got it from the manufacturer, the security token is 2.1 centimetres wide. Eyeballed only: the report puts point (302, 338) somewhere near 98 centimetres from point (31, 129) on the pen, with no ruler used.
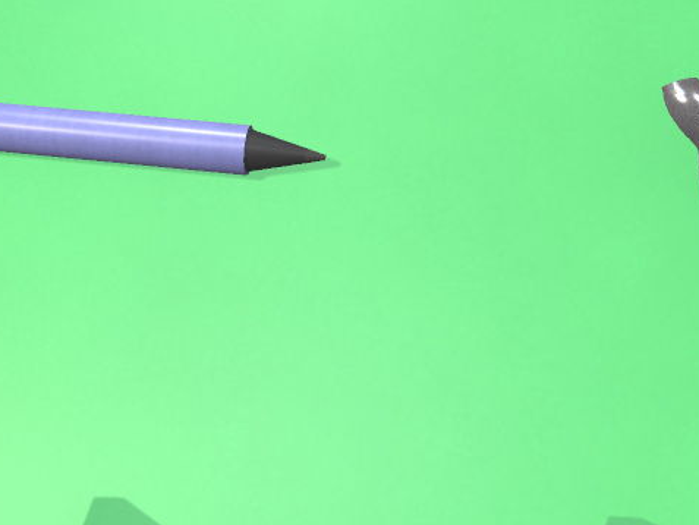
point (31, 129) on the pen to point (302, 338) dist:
5 centimetres.
